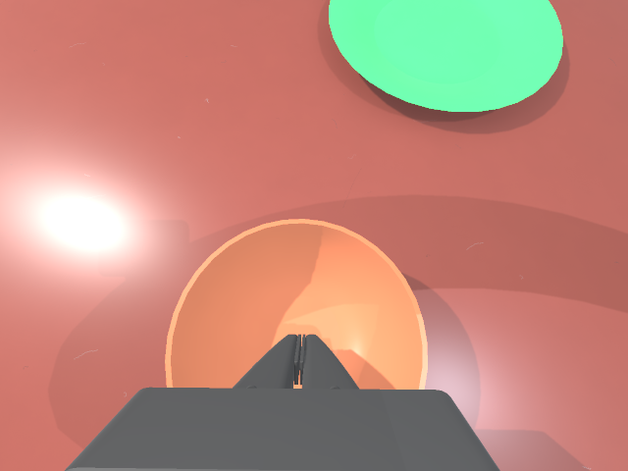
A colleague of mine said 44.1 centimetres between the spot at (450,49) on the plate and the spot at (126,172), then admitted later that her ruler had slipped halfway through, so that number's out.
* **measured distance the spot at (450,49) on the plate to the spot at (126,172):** 34.5 centimetres
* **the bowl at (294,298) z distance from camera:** 21.1 centimetres
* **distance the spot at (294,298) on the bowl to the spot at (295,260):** 3.1 centimetres
